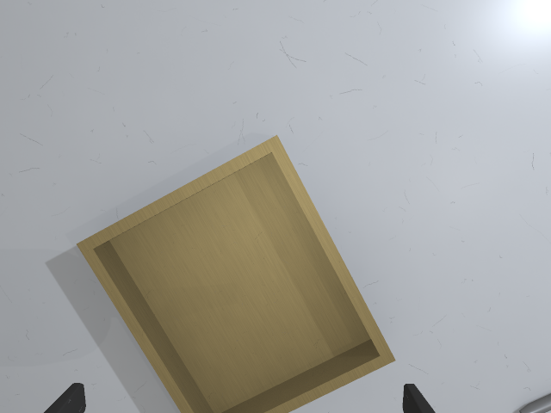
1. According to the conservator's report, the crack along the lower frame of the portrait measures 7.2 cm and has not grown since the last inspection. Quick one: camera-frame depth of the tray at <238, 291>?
22.3 cm
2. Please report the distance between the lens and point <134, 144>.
21.4 cm
